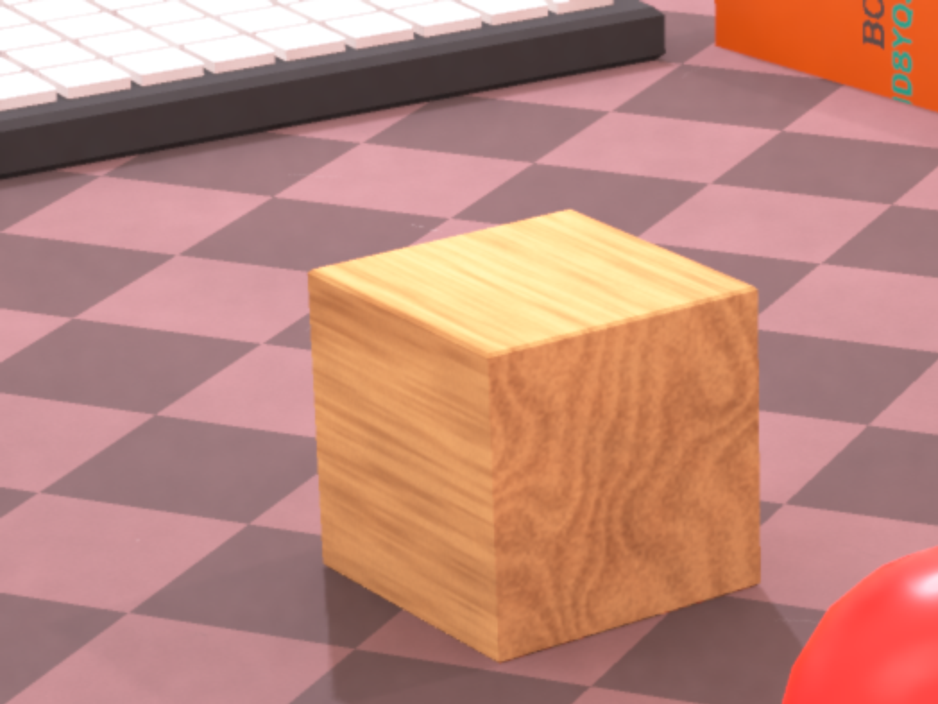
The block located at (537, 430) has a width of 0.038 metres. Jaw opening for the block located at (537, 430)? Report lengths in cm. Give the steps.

True size = 3.8 cm (from the question)
There's nothing to calculate: the width is 3.8 cm.
